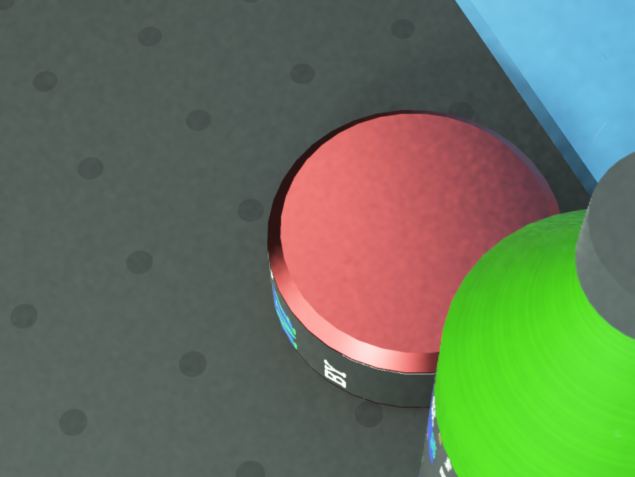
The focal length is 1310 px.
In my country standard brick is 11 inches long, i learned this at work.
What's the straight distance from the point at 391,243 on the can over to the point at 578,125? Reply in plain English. The distance is about 3 inches.
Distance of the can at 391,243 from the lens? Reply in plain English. The can at 391,243 sits about 15 inches away.
